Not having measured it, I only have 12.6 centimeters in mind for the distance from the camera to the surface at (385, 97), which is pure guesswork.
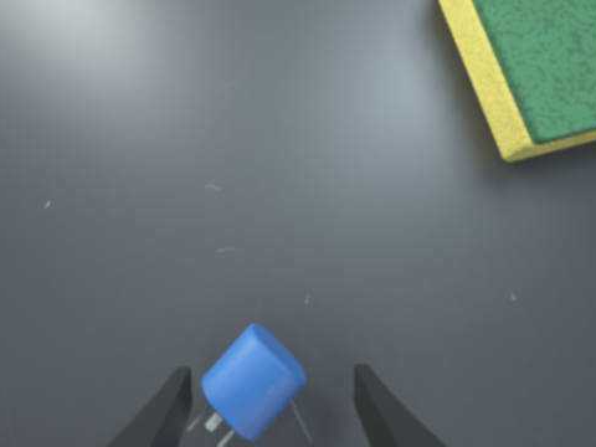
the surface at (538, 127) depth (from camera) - 14.5 centimeters
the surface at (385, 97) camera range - 17.6 centimeters
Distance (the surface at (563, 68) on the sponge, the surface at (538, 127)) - 3 centimeters
